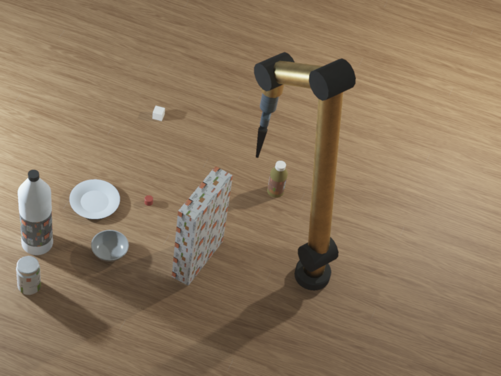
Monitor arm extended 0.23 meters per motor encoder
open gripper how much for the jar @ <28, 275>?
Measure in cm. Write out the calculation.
Depth ≈ 321.2 cm
Opposite edges: (16, 276), (40, 274)
Apparent size = √((40 - 16)² + (276 - 274)²) = 24 px
Focal length ≈ 1190 px
True size = depth · apparent size / focal length = 321.2 · 24 / 1190 = 6.5 cm
